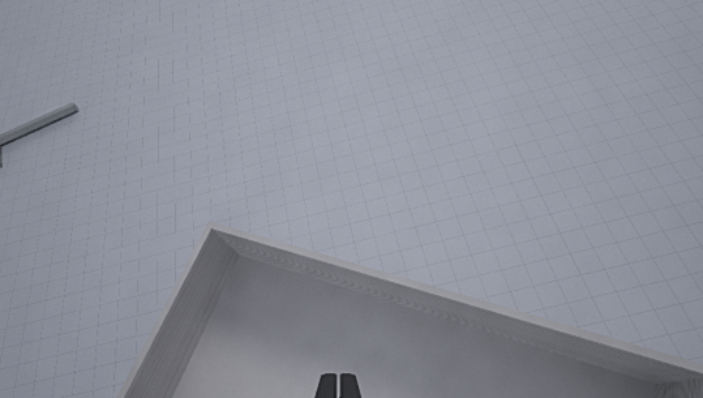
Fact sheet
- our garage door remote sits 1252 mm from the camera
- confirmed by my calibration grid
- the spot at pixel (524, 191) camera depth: 260 mm
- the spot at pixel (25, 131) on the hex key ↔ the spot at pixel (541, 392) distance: 443 mm
